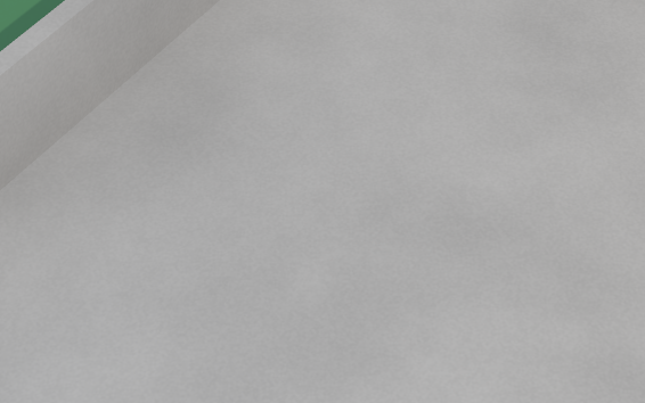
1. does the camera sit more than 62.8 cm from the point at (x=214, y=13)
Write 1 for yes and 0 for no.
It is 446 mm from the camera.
0
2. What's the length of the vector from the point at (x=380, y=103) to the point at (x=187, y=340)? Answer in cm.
9.9
